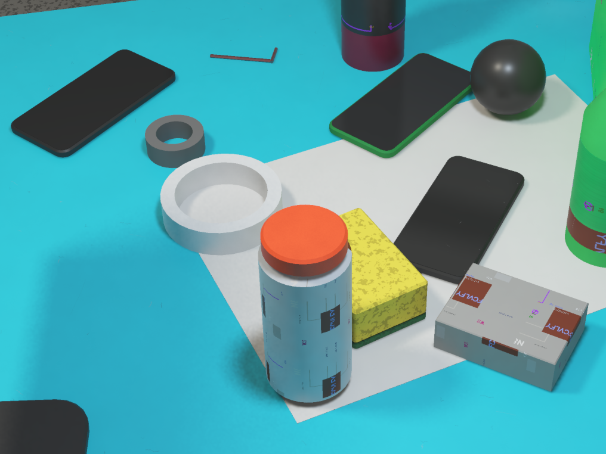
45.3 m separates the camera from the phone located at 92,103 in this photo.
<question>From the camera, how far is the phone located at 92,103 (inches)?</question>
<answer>45.3 m can't be right. It looks like about 45.3 inches.</answer>
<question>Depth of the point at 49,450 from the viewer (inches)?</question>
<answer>It's 33.7 inches away.</answer>
